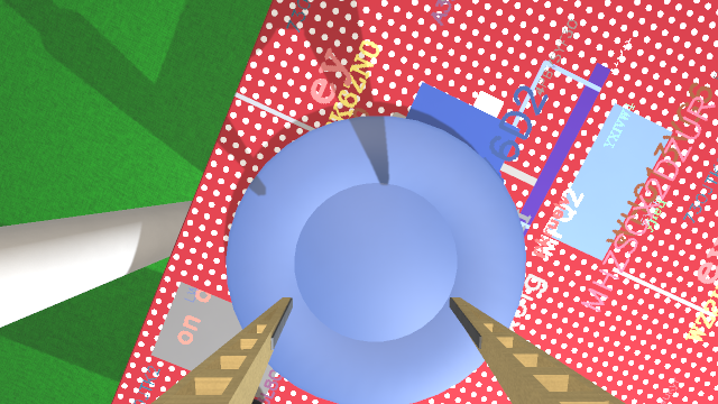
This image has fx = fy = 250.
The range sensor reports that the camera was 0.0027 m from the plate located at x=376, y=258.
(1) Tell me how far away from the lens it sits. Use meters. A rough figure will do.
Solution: It looks closer to 0.21 m, so I'd double-check that 0.0027 m.
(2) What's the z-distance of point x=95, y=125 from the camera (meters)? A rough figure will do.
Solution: 0.88 m
